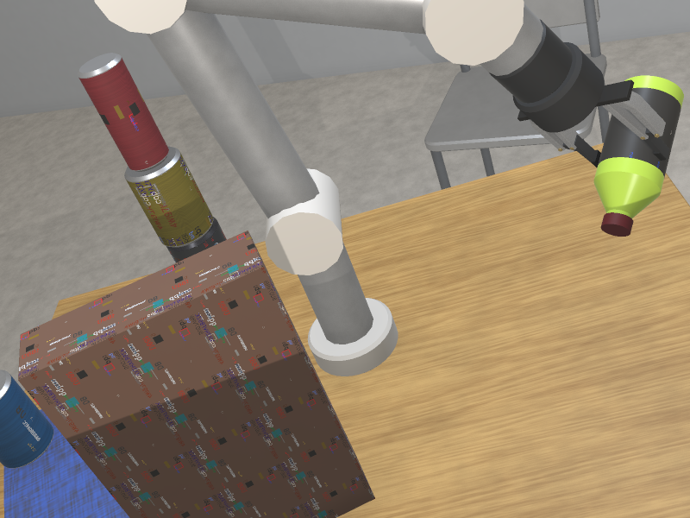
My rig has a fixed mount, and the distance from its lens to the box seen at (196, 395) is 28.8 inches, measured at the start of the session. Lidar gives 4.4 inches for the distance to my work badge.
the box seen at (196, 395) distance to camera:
28.8 inches.
